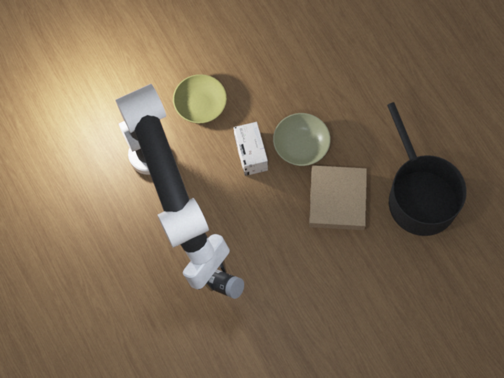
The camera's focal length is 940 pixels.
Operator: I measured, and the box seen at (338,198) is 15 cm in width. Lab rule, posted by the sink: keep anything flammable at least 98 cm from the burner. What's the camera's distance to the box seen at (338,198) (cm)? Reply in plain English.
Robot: The distance from the camera to the box seen at (338,198) is 256 cm.
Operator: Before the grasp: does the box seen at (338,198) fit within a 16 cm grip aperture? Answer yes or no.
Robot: Yes.
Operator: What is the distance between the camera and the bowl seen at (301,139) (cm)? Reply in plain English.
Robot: The camera depth at the bowl seen at (301,139) is 266 cm.
